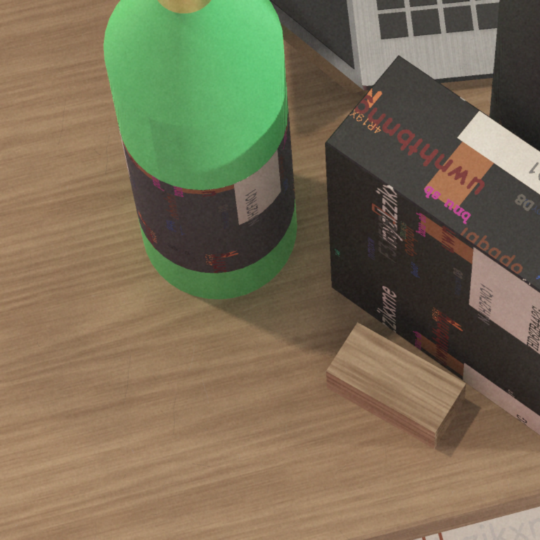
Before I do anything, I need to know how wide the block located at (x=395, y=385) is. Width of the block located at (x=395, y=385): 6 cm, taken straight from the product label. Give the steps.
True size ~ 6.0 cm (given)
So the width is 6.0 cm.
